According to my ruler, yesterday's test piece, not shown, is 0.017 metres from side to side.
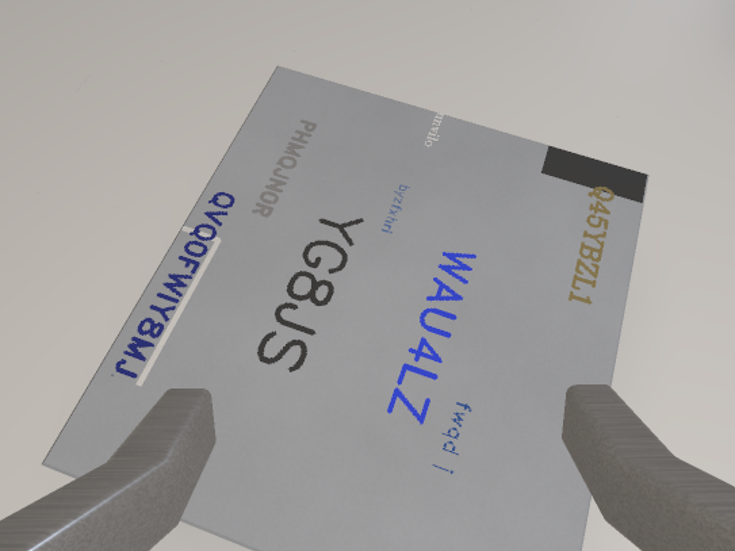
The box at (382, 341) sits 0.172 metres from the camera.
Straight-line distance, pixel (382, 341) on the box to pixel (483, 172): 0.071 metres.
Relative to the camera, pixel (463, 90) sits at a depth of 0.284 metres.
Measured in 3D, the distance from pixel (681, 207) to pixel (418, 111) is 0.134 metres.
